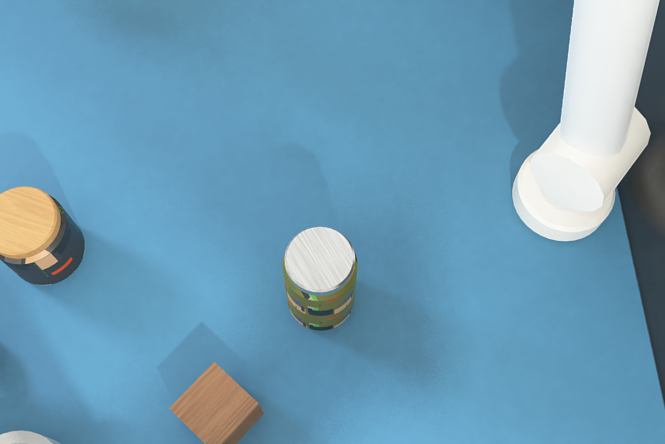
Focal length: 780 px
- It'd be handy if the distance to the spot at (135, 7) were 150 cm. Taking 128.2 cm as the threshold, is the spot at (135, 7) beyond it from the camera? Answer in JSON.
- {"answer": false}
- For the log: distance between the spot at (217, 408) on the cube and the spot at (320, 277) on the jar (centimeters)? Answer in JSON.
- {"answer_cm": 16.2}
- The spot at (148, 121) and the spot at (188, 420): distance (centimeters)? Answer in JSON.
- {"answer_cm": 37.3}
